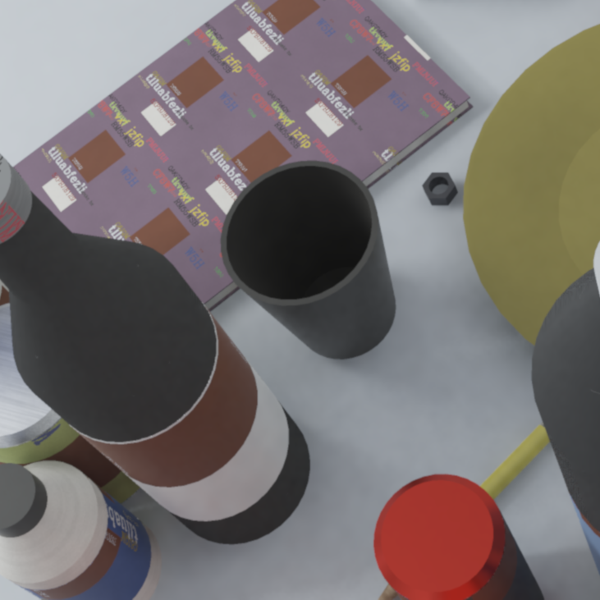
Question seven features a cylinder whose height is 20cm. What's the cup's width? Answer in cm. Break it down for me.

Depth ≈ 71.7 cm
Edges: (270, 313), (372, 196)
Size in the image = sqrt((372 - 270)^2 + (313 - 196)^2) = 155 px
Focal length ≈ 1510 px
Physical size = depth * size in the image / focal length = 71.7 * 155 / 1510 = 7.4 cm
